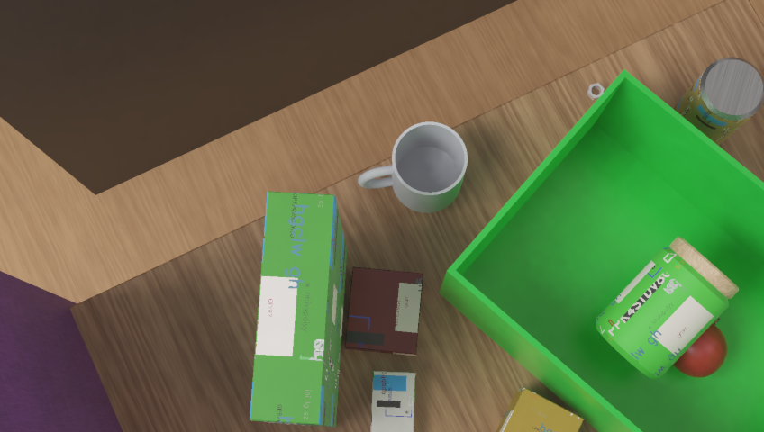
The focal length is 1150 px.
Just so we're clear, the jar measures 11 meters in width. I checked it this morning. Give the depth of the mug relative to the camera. 1.253 meters.
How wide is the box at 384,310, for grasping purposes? 0.074 meters.
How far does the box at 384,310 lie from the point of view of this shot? 1.202 meters.
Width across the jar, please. I think there's been a mix-up: it looks like 0.083 meters, not 11 meters.
